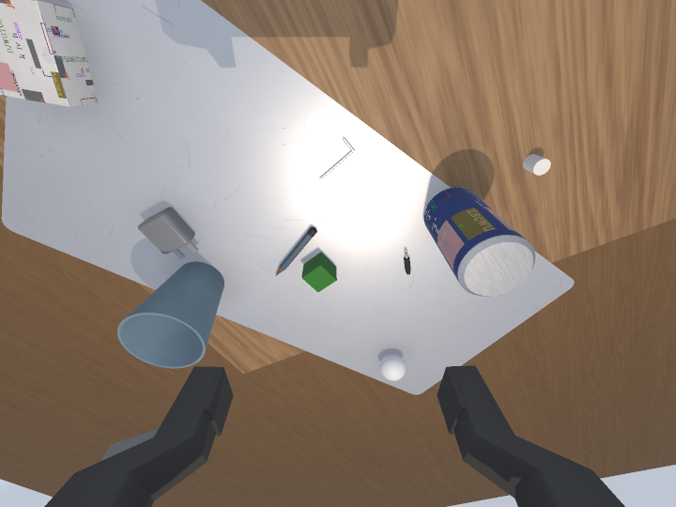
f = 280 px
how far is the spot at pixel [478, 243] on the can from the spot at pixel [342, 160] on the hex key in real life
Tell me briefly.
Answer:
About 0.164 m, straight-line.
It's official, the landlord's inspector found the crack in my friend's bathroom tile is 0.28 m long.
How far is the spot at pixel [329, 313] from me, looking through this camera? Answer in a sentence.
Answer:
It's roughly 0.441 m from the lens.
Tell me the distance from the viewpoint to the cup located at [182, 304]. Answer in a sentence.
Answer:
Its depth is about 0.309 m.
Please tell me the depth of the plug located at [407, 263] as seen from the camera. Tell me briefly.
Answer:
Roughly 0.382 m.
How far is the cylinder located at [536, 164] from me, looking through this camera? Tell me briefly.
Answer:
Close to 0.301 m.
